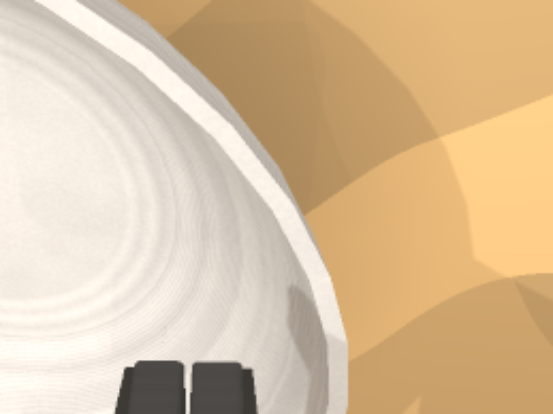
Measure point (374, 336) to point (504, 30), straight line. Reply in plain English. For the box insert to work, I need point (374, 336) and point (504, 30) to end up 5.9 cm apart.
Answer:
The vector from point (374, 336) to point (504, 30) has a length of 7.7 cm.
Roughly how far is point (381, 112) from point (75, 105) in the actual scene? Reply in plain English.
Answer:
As the crow flies, point (381, 112) to point (75, 105) is 5.6 cm.
